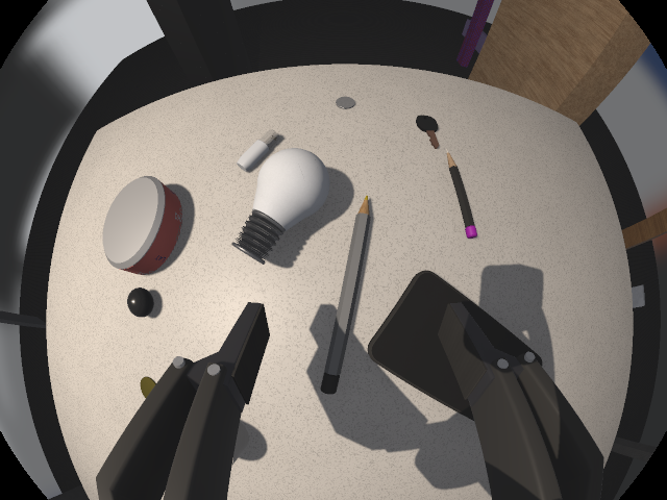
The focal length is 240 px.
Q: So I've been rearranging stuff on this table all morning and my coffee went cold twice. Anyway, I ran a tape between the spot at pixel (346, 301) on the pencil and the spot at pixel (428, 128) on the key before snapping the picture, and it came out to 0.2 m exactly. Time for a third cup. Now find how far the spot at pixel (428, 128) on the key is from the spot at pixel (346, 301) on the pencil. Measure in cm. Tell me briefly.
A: Straight line: 20 cm.
